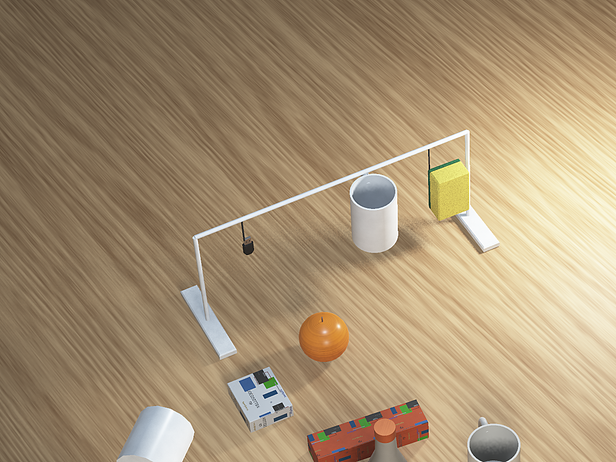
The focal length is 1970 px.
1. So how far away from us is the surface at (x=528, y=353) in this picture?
Roughly 310 cm.
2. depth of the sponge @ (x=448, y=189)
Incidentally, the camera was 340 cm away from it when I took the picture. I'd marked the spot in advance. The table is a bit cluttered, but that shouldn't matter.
340 cm.
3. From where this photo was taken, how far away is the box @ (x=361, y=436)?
Roughly 316 cm.
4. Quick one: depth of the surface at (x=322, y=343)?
Roughly 328 cm.
